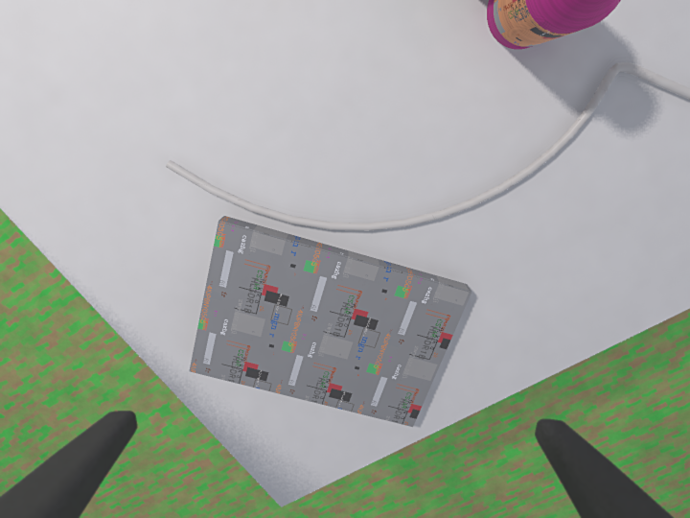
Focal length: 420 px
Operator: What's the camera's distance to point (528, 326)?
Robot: Roughly 14.7 inches.
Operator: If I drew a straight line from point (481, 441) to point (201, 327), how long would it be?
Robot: Roughly 50.7 inches.
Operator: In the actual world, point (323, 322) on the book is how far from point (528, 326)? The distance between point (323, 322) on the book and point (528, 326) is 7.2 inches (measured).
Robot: 7.2 inches.
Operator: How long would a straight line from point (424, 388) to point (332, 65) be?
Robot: Roughly 11 inches.
